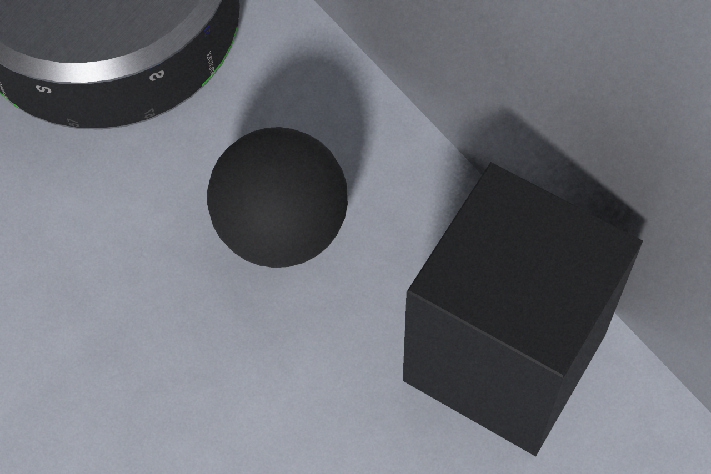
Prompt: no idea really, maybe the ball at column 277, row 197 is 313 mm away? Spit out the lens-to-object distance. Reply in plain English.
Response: The z-distance from the camera to the ball at column 277, row 197 is 372 mm.

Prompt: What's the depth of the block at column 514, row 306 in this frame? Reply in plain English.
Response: The depth of the block at column 514, row 306 is 329 mm.

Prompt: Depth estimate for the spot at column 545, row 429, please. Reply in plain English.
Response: The spot at column 545, row 429 has a depth from the camera of 357 mm.

